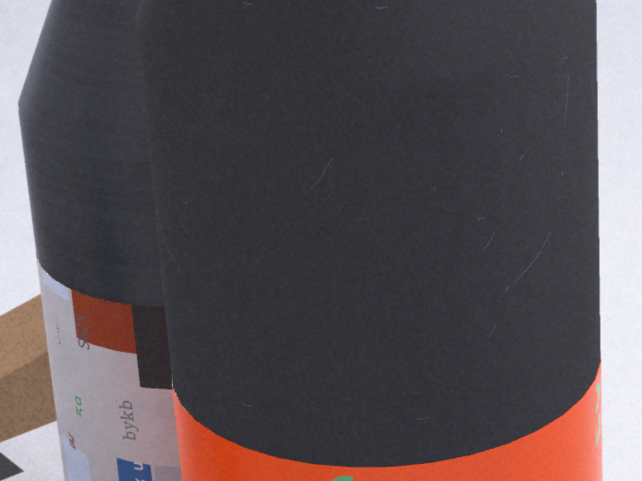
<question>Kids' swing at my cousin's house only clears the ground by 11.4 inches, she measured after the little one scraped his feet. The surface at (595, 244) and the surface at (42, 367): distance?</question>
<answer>13 inches</answer>
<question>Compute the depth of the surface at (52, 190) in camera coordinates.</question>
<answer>21.1 inches</answer>
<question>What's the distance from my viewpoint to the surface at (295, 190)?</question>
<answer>17.1 inches</answer>
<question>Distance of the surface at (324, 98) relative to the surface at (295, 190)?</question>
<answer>0.8 inches</answer>
